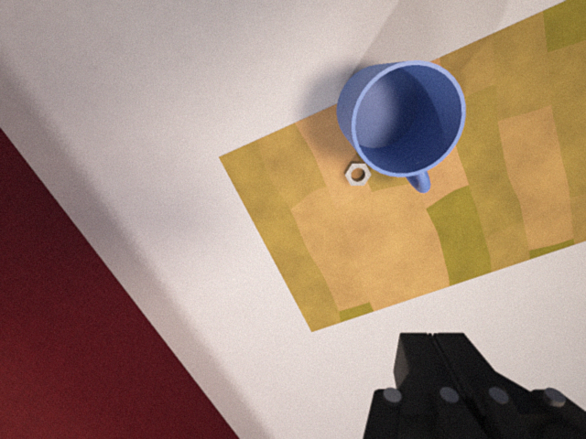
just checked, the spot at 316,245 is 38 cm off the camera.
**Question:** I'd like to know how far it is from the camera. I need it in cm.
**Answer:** 38 cm

